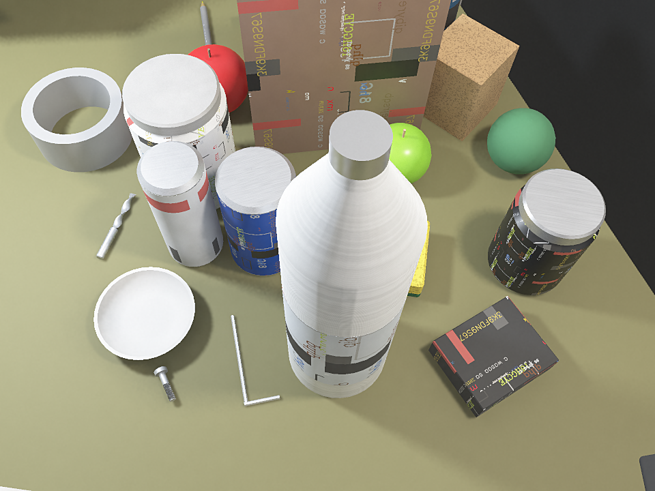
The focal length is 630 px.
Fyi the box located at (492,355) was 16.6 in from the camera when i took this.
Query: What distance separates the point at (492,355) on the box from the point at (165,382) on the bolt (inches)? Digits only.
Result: 8.6
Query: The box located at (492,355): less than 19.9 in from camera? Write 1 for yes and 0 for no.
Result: 1
